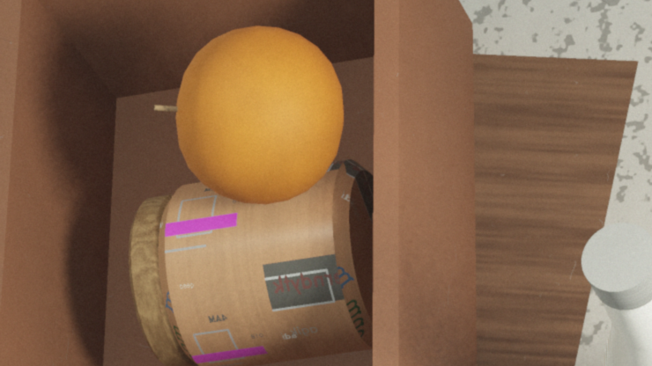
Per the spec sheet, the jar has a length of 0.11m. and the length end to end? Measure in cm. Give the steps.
Actual size ≈ 11.0 cm (given)
Answer: 11.0 cm
